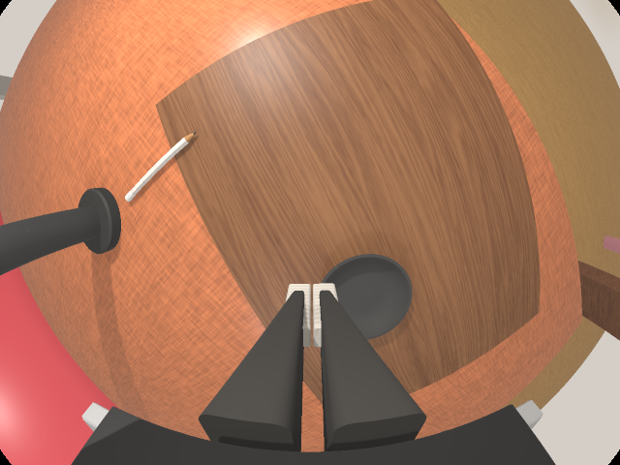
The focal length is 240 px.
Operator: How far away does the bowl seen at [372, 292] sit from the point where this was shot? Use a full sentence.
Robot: The bowl seen at [372, 292] has a depth from the camera of 23.6 cm.
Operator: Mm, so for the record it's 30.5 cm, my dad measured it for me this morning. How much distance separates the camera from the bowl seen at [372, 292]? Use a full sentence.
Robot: The z-distance from the camera to the bowl seen at [372, 292] is 30.5 cm.
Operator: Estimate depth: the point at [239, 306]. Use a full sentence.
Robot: The point at [239, 306] is at a depth of 32.5 cm.
